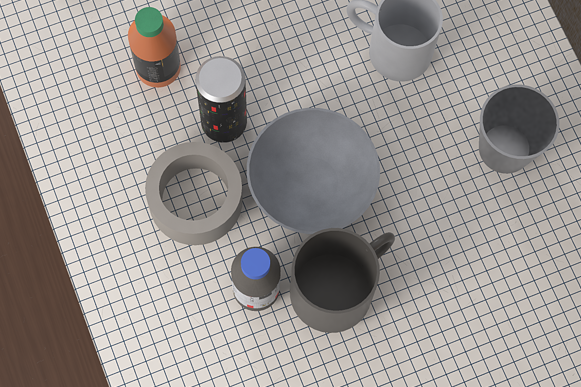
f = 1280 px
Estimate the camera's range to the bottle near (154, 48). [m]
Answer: I'd estimate 1.4 m.
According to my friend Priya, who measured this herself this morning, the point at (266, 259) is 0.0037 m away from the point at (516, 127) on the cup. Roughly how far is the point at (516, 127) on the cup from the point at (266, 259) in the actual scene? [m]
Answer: About 0.36 m, going by the photo. Is 0.0037 m a typo?
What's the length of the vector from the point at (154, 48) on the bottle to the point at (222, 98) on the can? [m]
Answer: Somewhere around 0.11 m.
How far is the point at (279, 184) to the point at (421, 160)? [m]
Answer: Close to 0.17 m.
